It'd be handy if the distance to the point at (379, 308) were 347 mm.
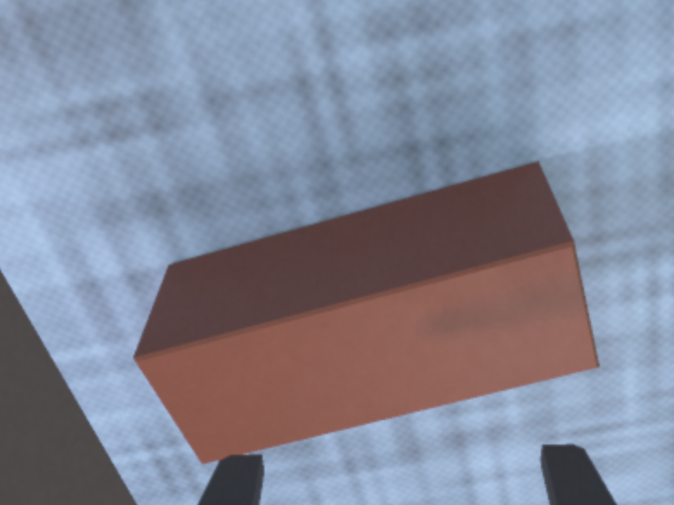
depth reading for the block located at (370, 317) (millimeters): 124
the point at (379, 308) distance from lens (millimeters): 123
